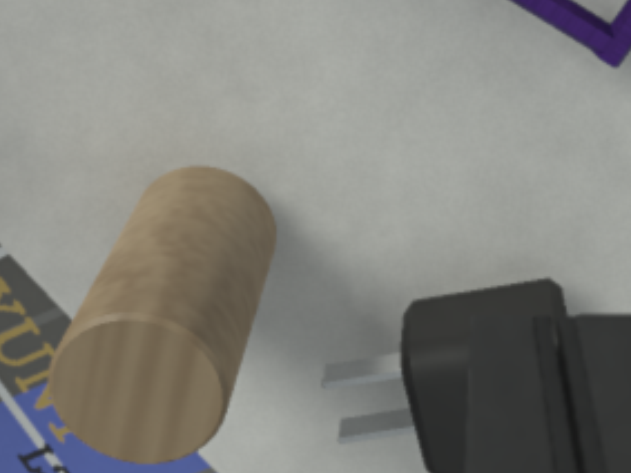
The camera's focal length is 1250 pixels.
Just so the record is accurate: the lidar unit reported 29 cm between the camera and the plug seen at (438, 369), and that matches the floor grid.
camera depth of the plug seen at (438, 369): 29 cm
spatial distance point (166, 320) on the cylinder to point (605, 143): 11.6 cm
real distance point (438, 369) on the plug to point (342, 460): 6.6 cm
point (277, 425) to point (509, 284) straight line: 7.7 cm
